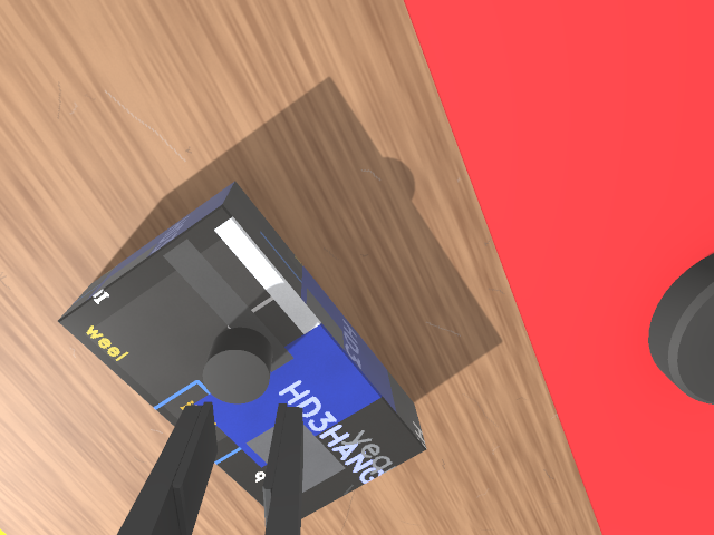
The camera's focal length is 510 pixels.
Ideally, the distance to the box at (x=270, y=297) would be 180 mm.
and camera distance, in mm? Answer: 214 mm.
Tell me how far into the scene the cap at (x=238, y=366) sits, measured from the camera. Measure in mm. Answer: 206 mm.
